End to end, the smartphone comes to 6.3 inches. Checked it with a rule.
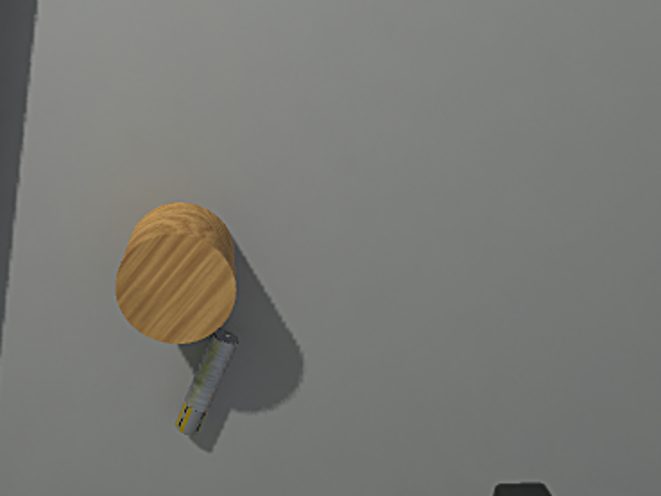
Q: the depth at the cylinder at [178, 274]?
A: Approximately 8.2 inches.
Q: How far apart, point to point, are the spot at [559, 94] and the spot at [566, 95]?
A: Approximately 0.1 inches.
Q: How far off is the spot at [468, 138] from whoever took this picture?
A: Approximately 9.5 inches.
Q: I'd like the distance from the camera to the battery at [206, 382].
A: Approximately 9.8 inches.
